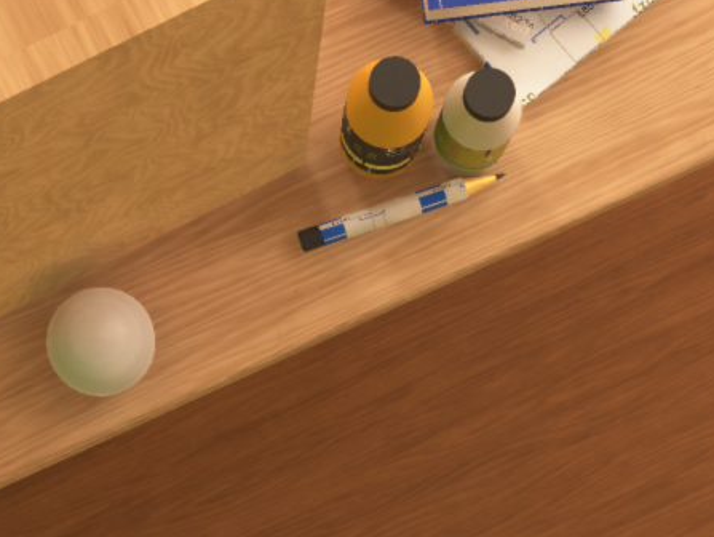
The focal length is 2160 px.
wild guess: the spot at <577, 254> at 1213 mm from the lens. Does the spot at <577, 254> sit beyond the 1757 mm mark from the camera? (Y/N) Y.
